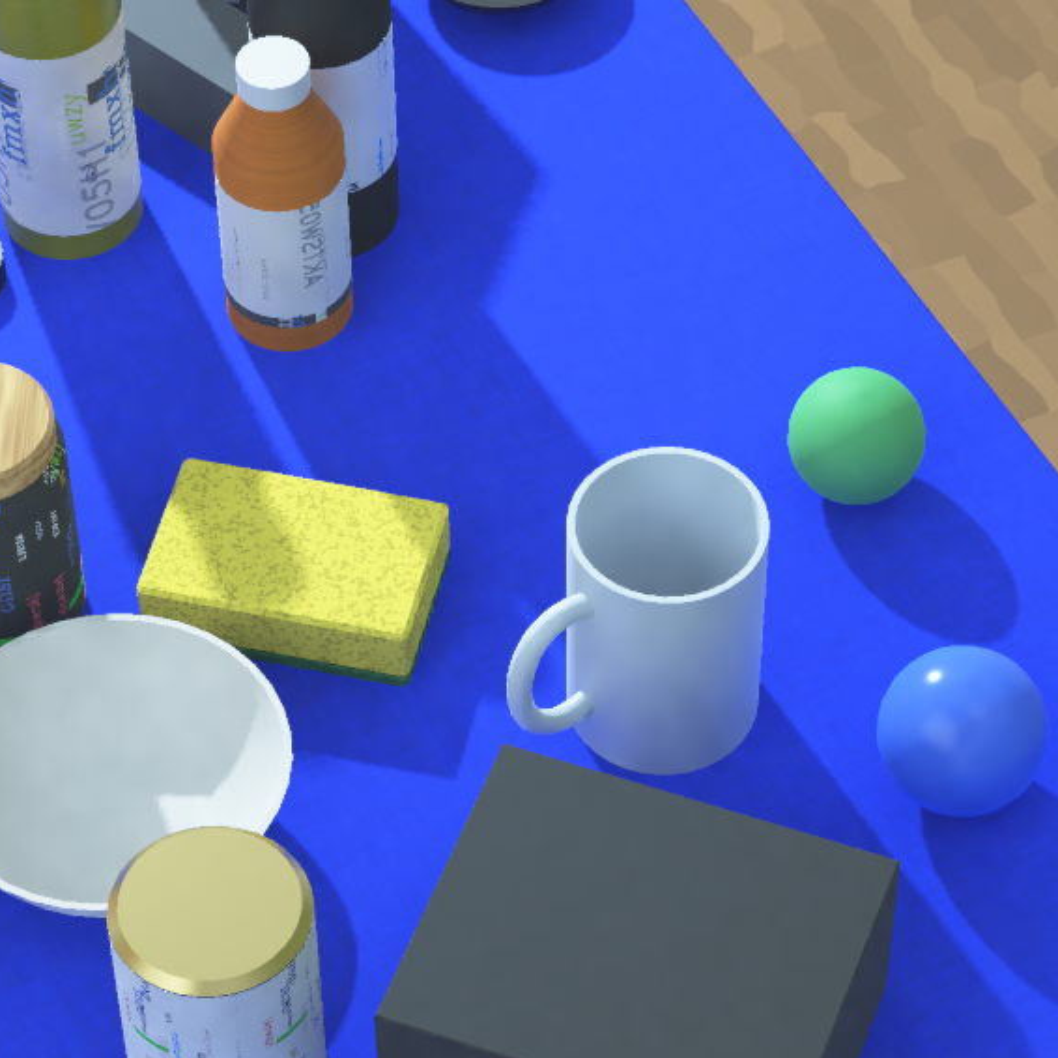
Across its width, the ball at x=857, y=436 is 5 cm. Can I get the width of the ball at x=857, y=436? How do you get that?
Real span = 5.0 cm (your figure)
Answer: 5.0 cm
